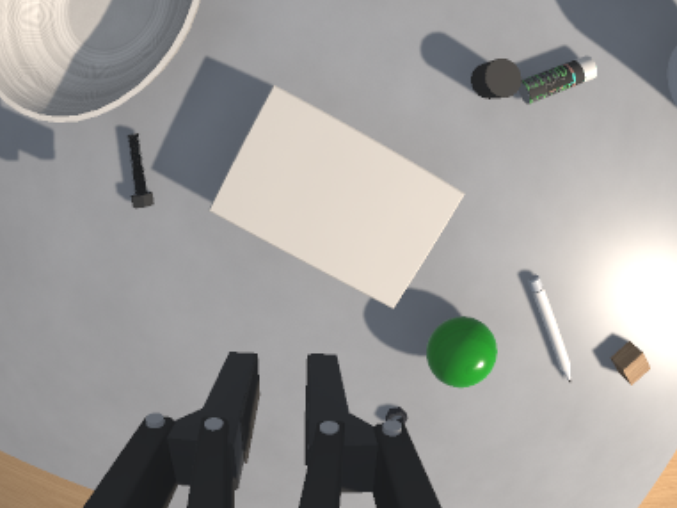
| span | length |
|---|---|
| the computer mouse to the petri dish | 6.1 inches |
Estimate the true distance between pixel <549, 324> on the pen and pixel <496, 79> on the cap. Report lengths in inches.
6.2 inches
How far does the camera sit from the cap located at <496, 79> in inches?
8.6 inches
